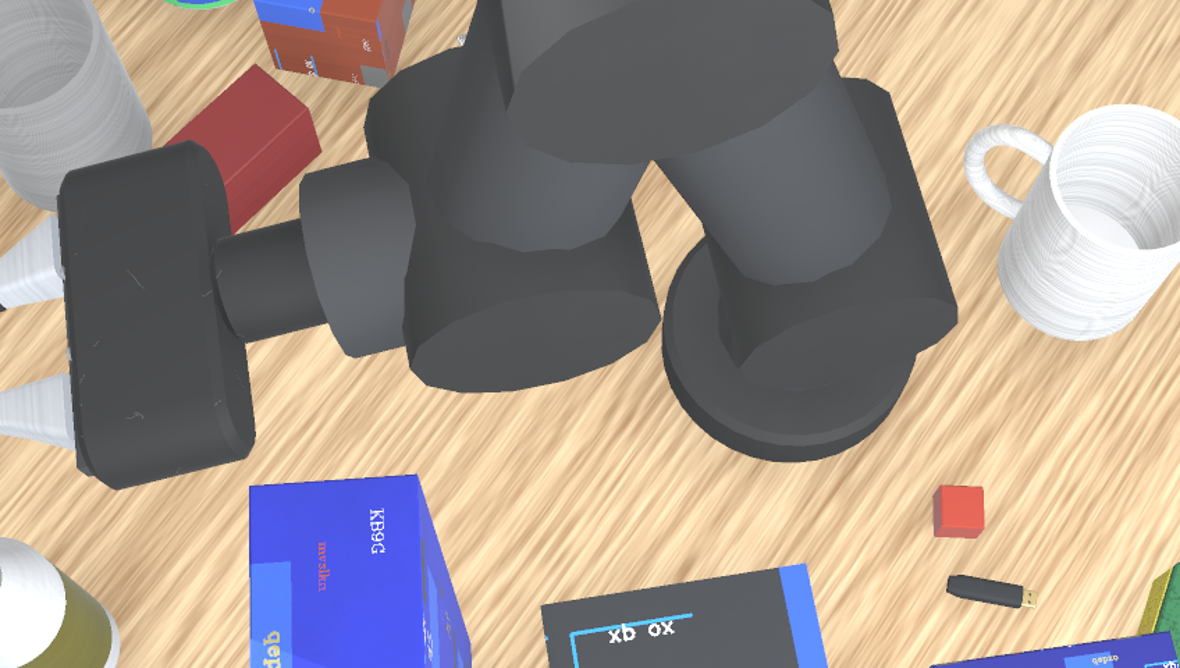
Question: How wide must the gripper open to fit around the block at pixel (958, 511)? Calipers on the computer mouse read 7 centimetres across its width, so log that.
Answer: about 2 centimetres

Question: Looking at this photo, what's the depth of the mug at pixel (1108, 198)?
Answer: about 86 centimetres

